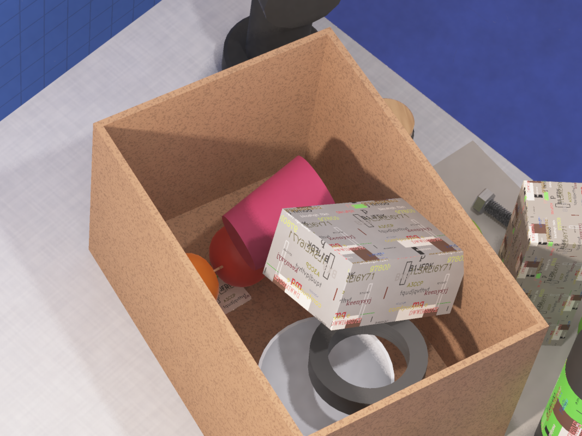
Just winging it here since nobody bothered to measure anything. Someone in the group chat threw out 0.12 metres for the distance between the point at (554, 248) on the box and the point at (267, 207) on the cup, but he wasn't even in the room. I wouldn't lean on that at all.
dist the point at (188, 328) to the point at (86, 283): 0.21 metres
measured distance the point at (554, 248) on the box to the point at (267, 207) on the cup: 0.28 metres
